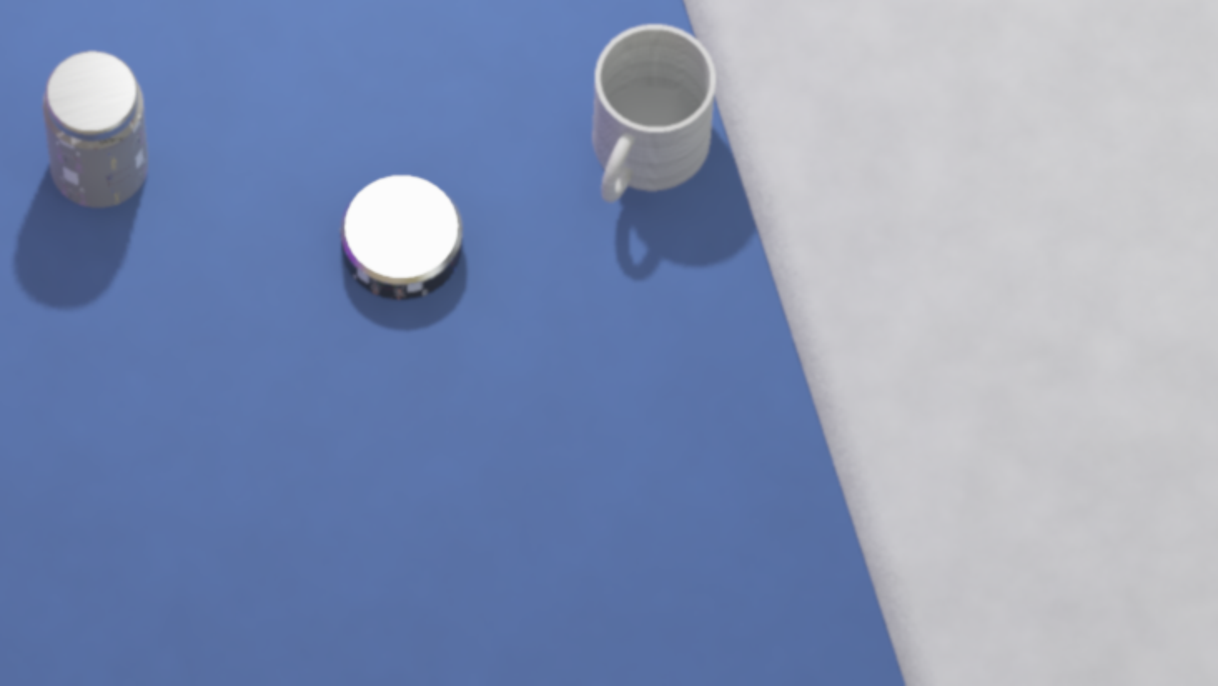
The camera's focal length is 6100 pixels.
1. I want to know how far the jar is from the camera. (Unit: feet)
13.8 ft
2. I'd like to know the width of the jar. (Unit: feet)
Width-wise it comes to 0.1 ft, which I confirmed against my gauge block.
0.1 ft
